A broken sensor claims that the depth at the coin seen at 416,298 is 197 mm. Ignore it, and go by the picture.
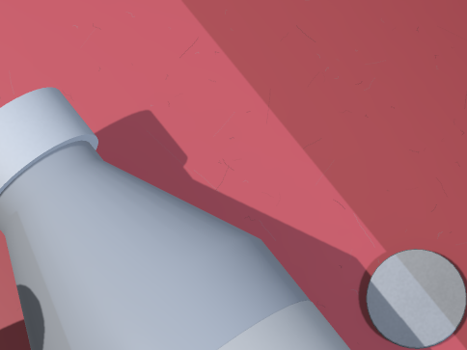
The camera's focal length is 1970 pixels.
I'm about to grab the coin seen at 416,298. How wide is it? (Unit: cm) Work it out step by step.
Distance ≈ 44.1 cm
Endpoints: (367, 298), (466, 298)
Apparent size = 466 - 367 = 99 px
Real size = distance * apparent size / focal length = 44.1 * 99 / 1970 = 2.2 cm
